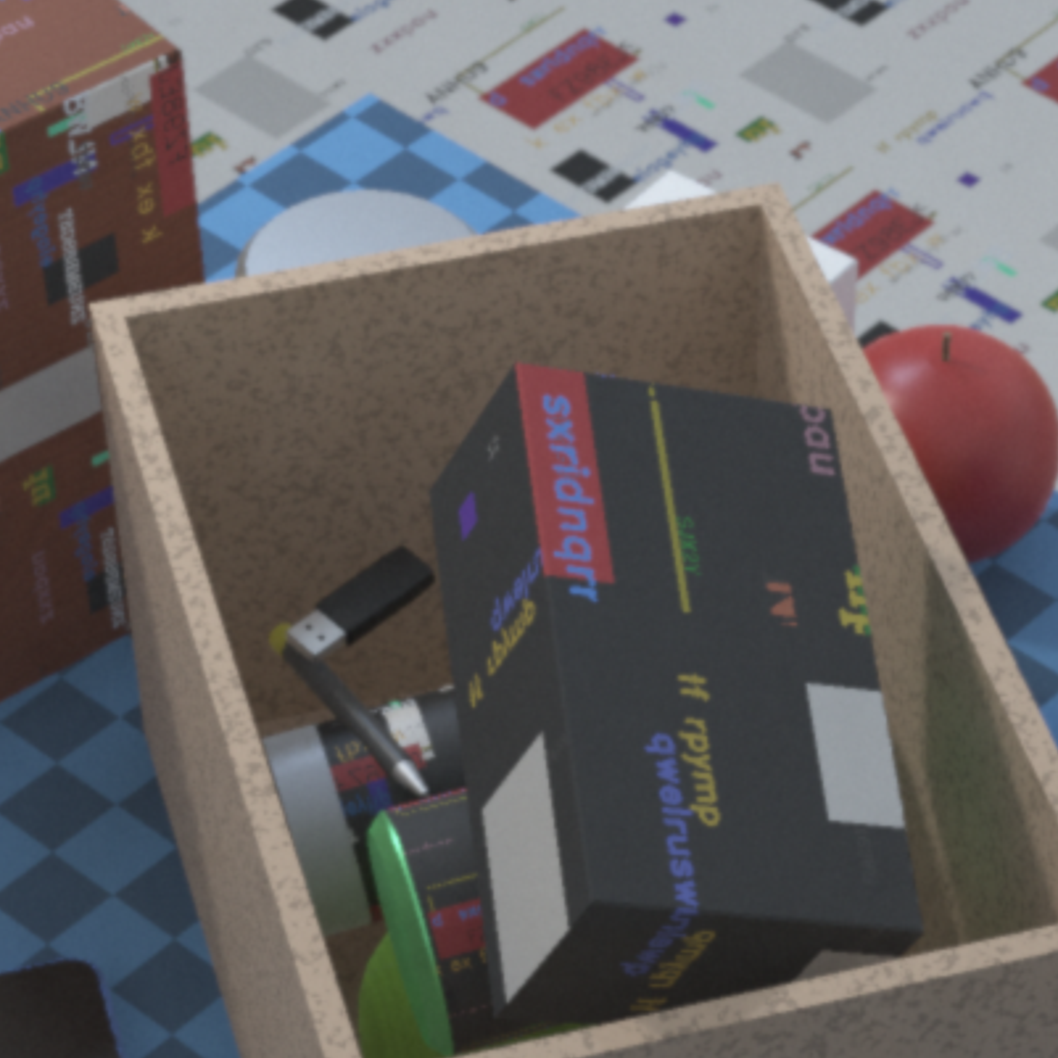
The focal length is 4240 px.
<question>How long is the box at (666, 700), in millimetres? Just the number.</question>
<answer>161</answer>
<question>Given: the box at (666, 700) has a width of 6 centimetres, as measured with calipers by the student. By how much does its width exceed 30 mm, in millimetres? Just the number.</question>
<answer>30</answer>
